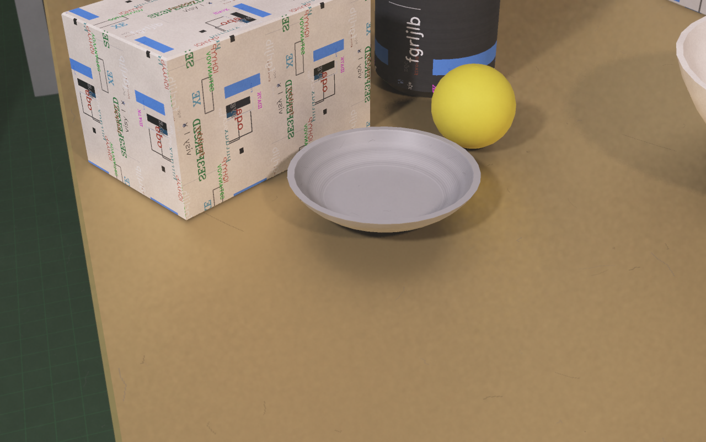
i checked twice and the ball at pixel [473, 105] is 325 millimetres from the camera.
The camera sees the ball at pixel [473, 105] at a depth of 325 millimetres.
